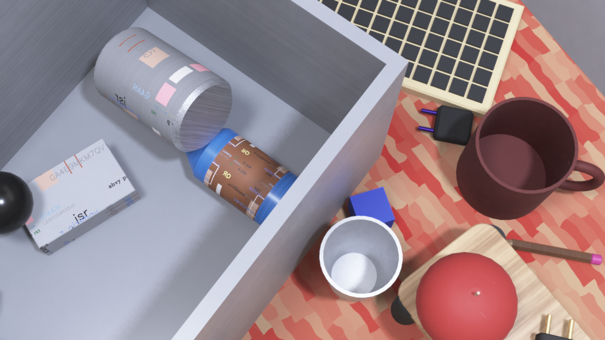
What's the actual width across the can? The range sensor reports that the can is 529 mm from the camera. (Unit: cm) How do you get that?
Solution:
Depth = 52.9 cm (your figure)
Edge pixels: (140, 122), (185, 54)
Span in the image = √((185 - 140)² + (122 - 54)²) = 82 px
Focal length ≈ 830 px
Real span = depth · span in the image / focal length = 52.9 · 82 / 830 = 5.2 cm
